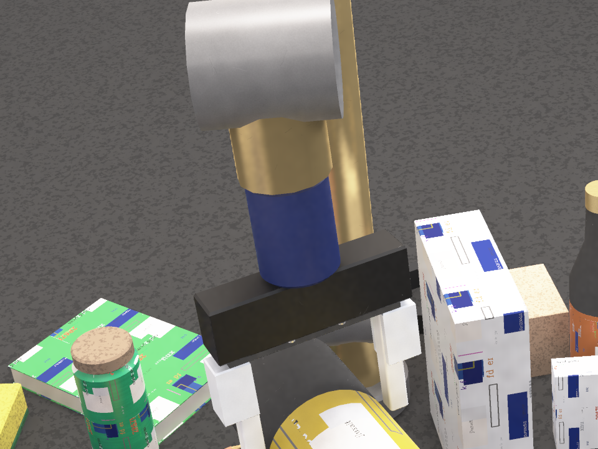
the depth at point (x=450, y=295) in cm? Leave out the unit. 108
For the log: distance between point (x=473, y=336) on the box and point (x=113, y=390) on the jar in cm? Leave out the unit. 34
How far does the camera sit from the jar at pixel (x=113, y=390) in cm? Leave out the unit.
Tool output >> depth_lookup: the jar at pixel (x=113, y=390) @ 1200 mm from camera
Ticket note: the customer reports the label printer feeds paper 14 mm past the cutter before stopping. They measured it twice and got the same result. 120
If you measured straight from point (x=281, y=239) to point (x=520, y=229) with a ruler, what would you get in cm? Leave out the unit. 82.2
